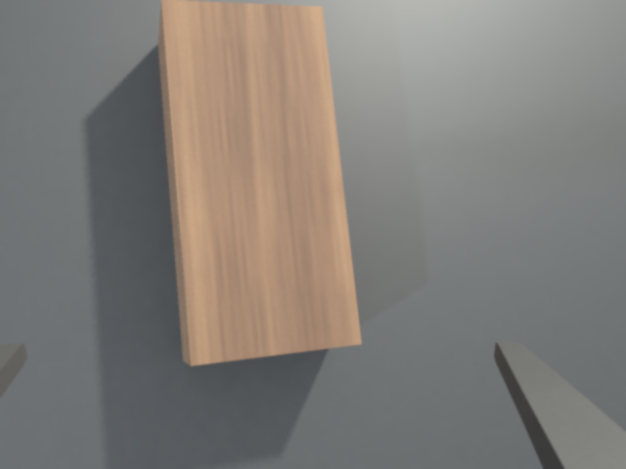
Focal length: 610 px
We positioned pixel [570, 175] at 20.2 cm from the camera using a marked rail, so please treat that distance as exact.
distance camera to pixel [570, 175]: 20.2 cm
